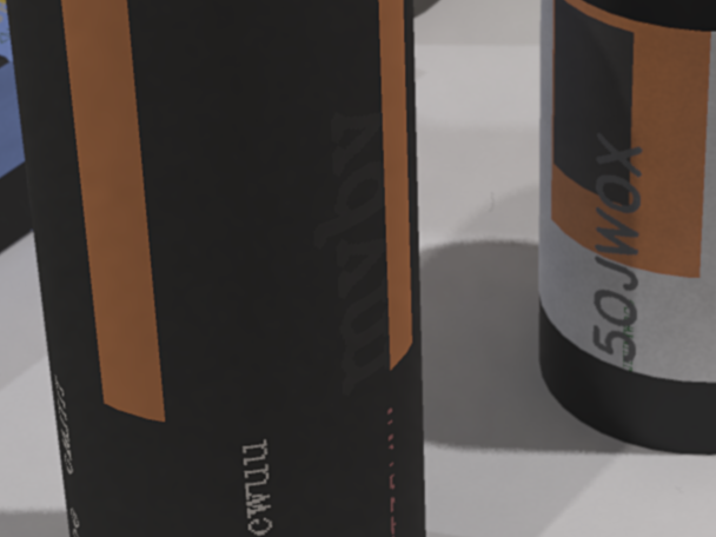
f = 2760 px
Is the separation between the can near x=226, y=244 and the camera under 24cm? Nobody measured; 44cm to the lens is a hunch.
No.

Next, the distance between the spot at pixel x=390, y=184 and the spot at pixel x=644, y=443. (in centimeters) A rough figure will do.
Roughly 11cm.

